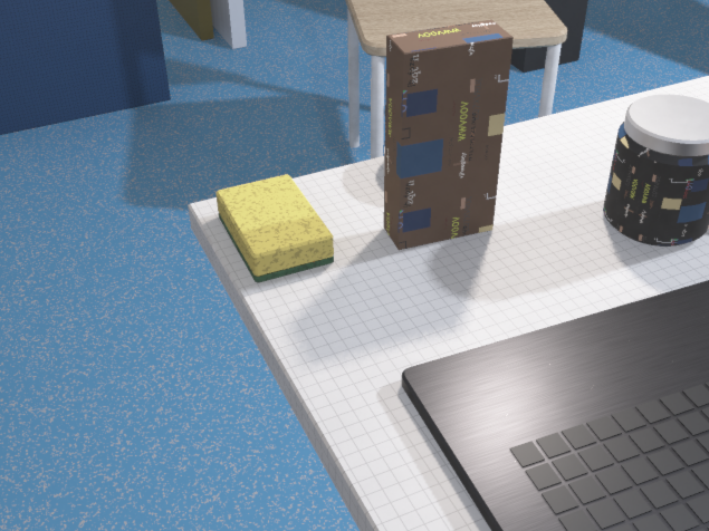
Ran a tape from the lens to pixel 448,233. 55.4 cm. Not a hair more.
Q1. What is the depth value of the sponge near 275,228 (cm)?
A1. ~53.3 cm

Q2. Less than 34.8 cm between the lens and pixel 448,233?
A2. No

